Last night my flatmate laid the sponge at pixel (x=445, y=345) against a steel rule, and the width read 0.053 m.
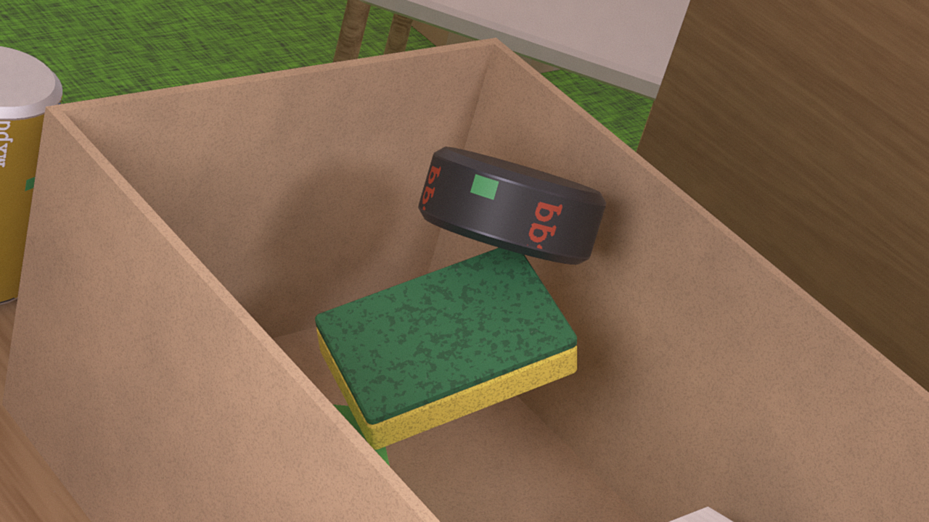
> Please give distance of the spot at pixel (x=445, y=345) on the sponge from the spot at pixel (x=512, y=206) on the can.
0.052 m
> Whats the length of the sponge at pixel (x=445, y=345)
0.079 m
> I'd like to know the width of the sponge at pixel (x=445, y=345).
0.053 m
